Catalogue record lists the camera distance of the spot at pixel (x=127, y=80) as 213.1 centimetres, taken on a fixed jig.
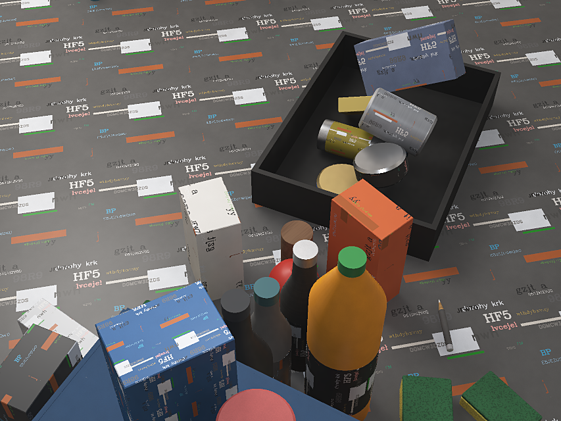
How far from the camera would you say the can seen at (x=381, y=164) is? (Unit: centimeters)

The camera sees the can seen at (x=381, y=164) at a depth of 174.9 centimetres.

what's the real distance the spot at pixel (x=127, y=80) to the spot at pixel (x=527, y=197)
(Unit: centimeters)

A straight line from the spot at pixel (x=127, y=80) to the spot at pixel (x=527, y=197) would be 105.6 centimetres long.

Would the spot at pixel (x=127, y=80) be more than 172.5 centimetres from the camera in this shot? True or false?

true

